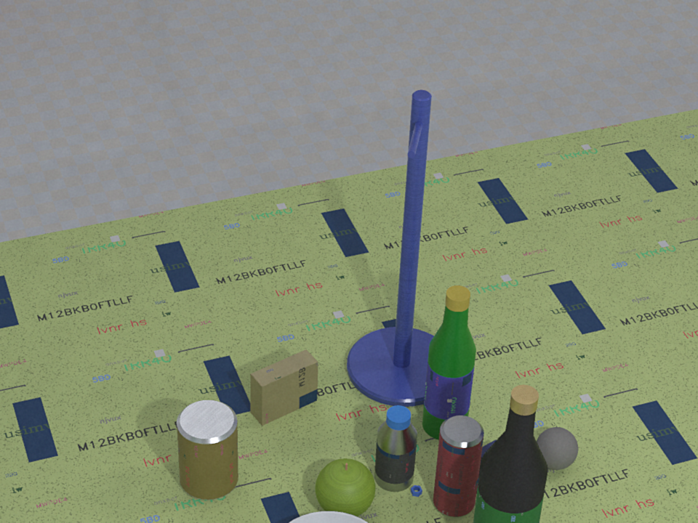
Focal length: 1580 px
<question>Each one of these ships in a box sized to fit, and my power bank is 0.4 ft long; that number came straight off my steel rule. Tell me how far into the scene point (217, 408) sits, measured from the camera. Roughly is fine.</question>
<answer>roughly 6 ft</answer>
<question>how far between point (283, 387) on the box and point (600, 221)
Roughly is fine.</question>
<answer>roughly 2 ft</answer>
